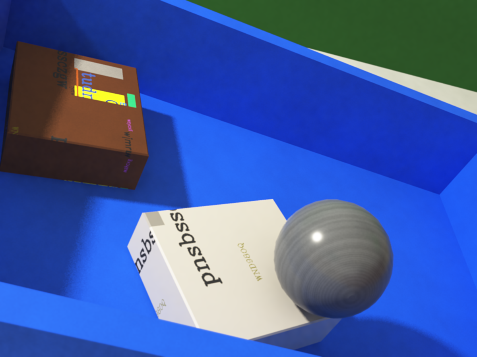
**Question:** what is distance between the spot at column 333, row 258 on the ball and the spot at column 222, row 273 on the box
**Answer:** A straight line from the spot at column 333, row 258 on the ball to the spot at column 222, row 273 on the box would be 5.9 cm long.

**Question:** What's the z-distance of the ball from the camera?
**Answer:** The depth of the ball is 25 cm.

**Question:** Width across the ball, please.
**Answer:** The true width of the ball is 5.5 cm.

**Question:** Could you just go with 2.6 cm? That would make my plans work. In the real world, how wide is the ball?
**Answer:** The ball measures 5.5 cm across.

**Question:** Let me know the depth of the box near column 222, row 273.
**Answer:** Seen from the camera, the box near column 222, row 273 lies at a depth of 28.1 cm.

